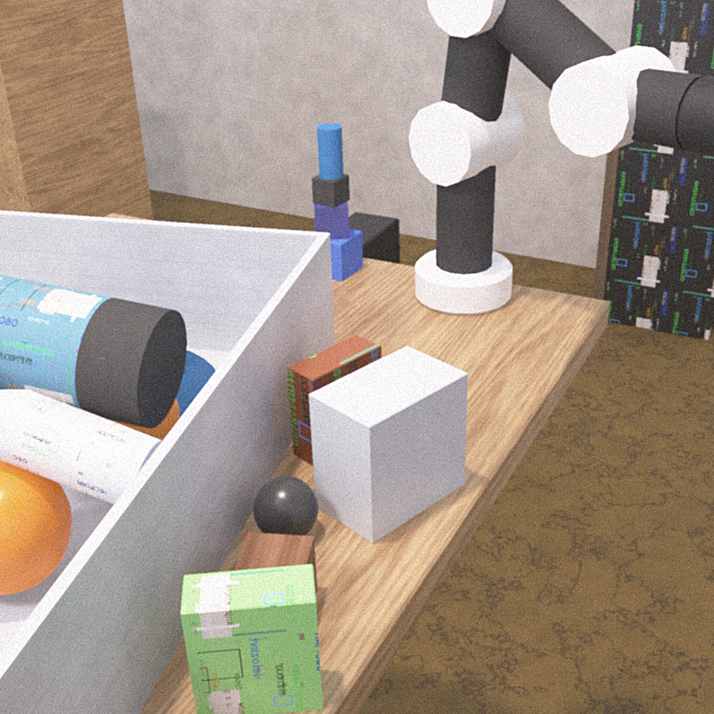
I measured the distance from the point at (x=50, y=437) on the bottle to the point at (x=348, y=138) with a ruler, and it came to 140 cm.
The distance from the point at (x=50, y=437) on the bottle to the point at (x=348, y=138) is 140 cm.
